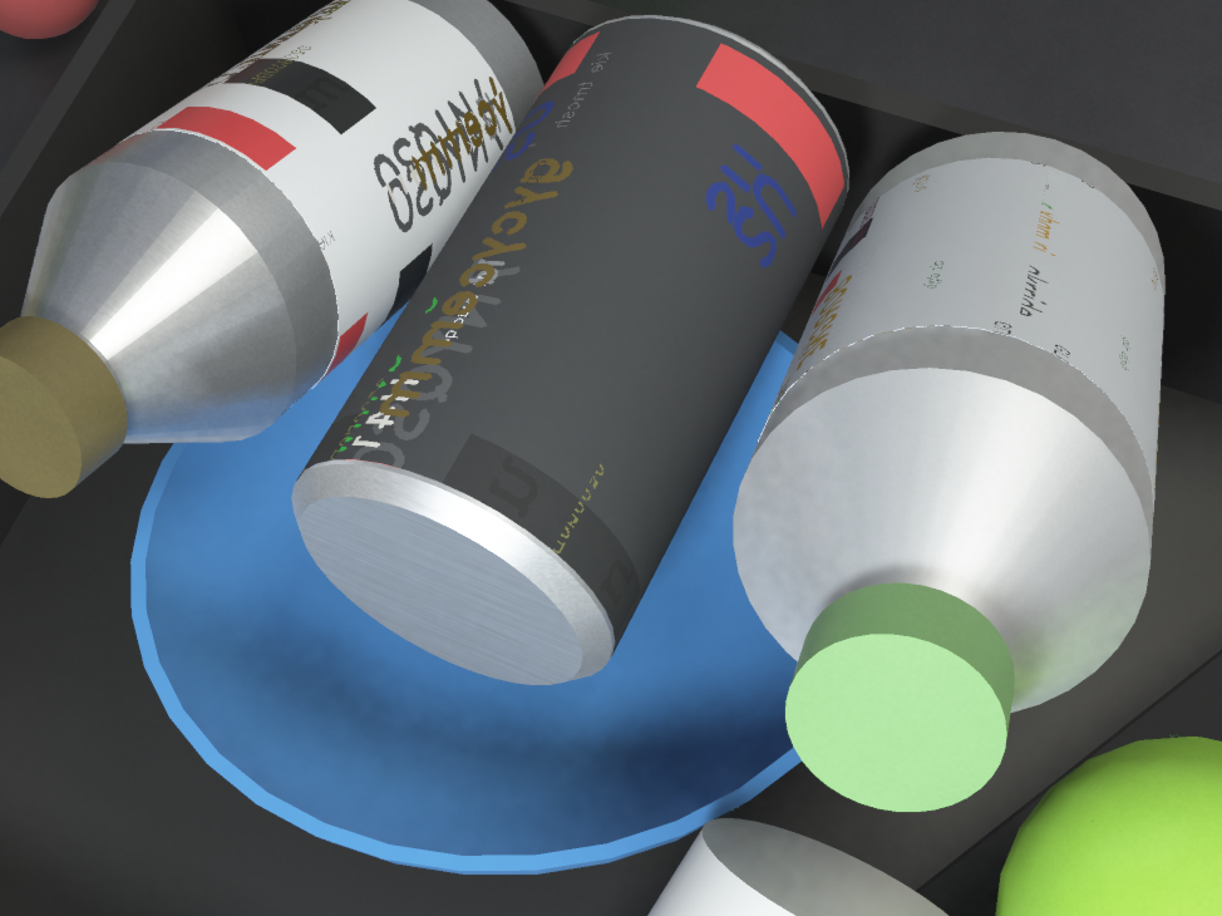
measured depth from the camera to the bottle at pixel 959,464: 27.1 cm
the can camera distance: 32.9 cm
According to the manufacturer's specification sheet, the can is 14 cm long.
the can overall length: 14 cm
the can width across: 6.7 cm
